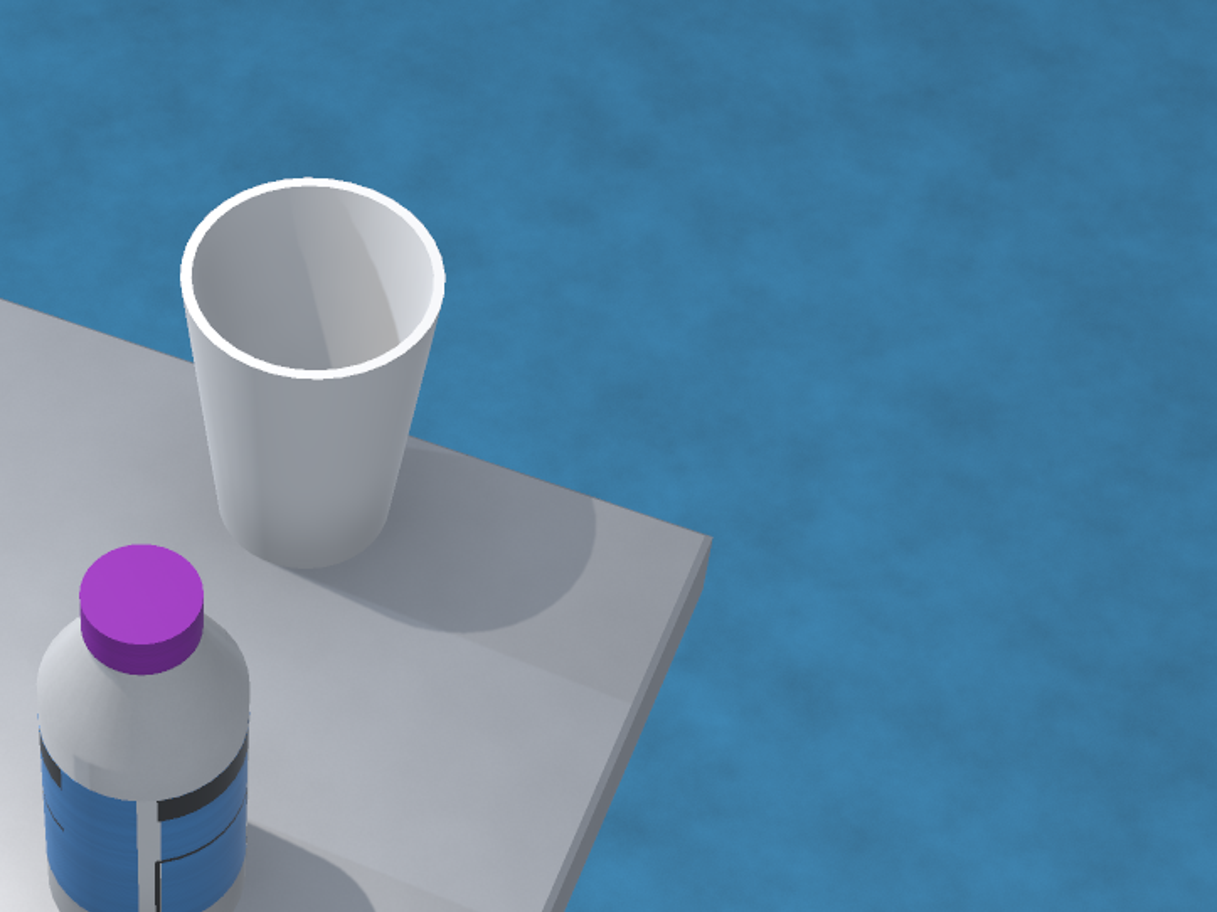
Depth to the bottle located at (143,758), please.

0.906 metres

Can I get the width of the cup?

0.064 metres

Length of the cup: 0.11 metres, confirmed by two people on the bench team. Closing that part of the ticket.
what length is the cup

0.11 metres

